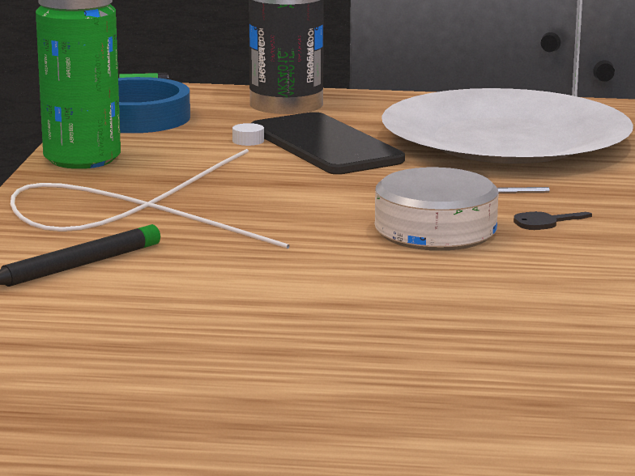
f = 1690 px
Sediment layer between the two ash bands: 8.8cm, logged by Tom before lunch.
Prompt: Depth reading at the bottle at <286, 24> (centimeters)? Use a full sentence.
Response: The bottle at <286, 24> sits 143.2cm from the camera.

